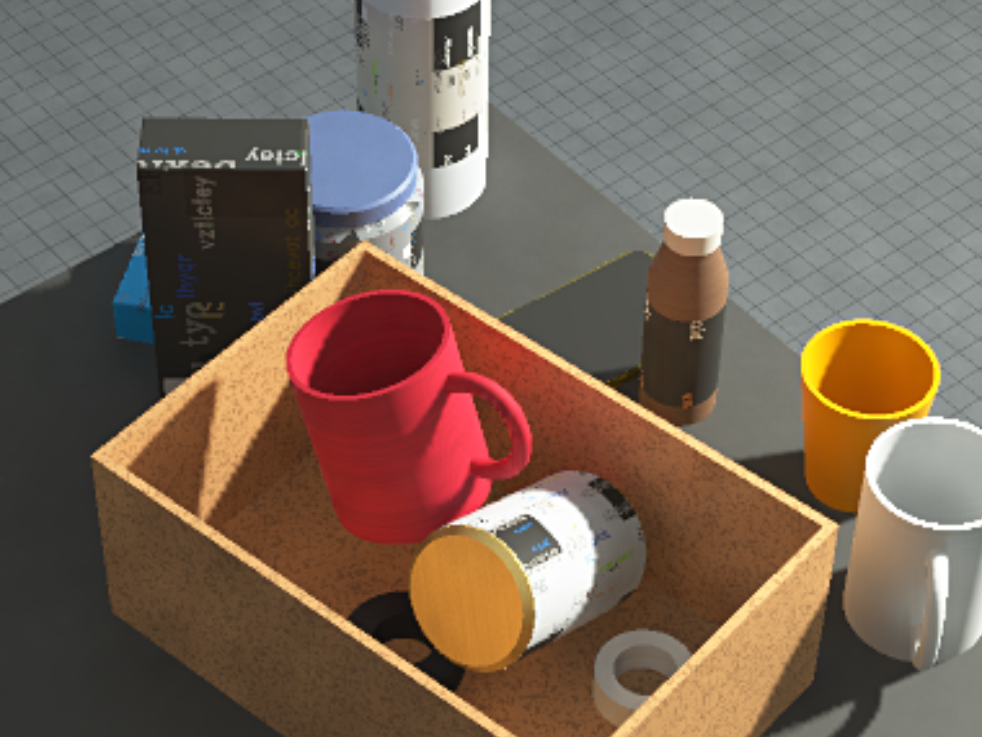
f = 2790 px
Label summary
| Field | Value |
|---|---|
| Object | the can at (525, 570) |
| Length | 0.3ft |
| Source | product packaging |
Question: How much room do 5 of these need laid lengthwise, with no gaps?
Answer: Going by the figure you gave, it's 1.5ft.

